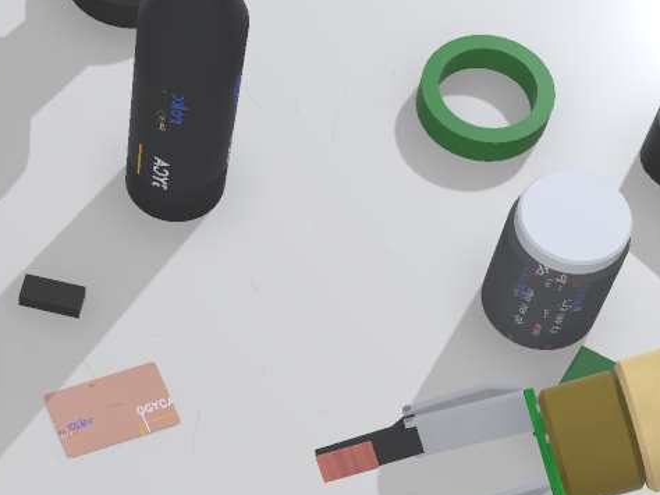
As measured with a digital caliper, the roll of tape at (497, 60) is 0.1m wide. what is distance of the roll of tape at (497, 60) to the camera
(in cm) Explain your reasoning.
Actual size = 10.0 cm (given)
Edge pixels: (422, 72), (546, 122)
Apparent size = sqrt((546 - 422)^2 + (122 - 72)^2) = 134 px
Focal length: about 2010 px
Distance from the camera = focal length * actual size / apparent size = 2010 * 10.0 / 134 = 150.0 cm
